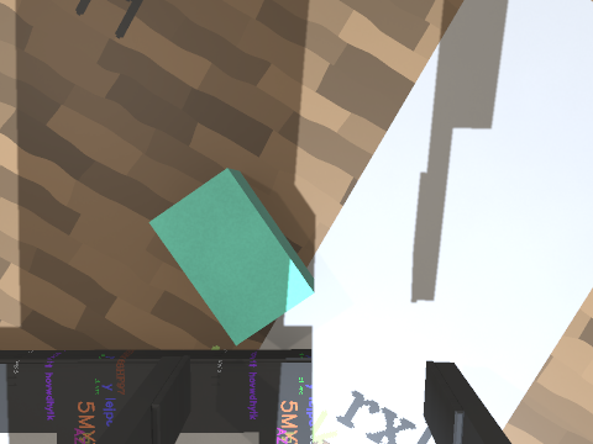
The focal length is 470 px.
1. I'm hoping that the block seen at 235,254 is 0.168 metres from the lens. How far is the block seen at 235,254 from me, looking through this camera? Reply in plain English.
It's 0.135 metres away.
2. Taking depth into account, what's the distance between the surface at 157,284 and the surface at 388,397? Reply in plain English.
roughly 0.086 metres
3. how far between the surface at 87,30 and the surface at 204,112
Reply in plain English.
Around 0.046 metres, point to point.
